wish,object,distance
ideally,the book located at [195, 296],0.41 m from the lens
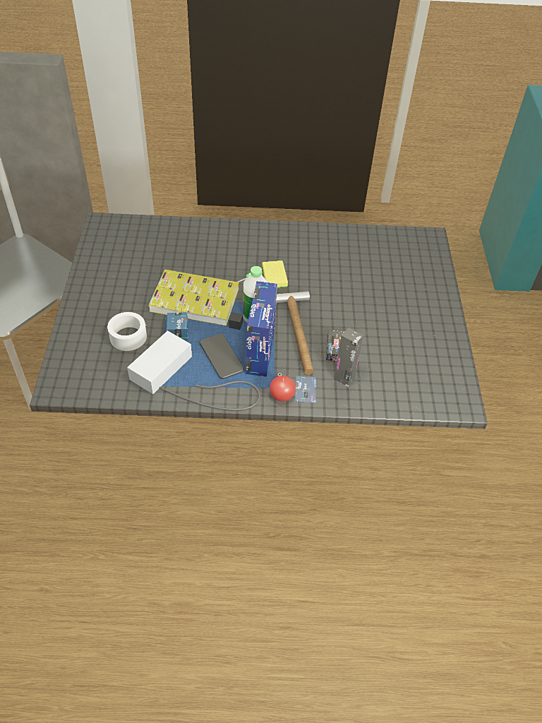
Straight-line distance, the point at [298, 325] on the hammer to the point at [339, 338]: 0.13 m.
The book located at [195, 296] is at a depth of 2.04 m.
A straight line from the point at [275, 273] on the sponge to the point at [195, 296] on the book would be 0.26 m long.
